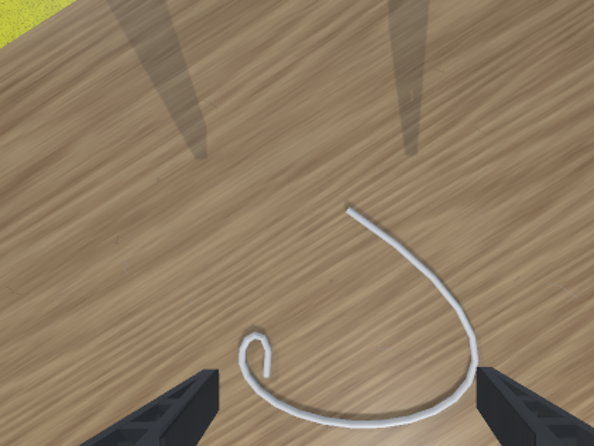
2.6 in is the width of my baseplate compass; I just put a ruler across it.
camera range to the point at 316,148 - 8.2 in
